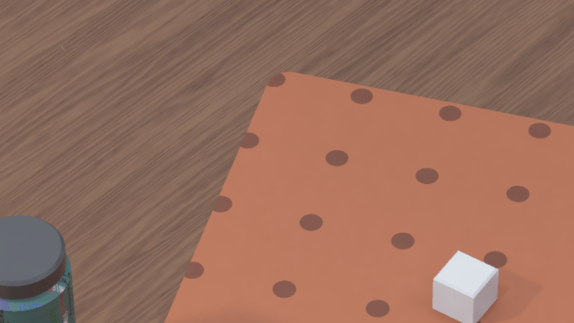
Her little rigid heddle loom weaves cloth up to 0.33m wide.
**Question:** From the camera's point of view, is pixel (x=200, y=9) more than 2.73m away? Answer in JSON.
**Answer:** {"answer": false}

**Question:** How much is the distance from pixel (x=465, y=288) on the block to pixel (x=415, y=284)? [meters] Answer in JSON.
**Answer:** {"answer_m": 0.05}

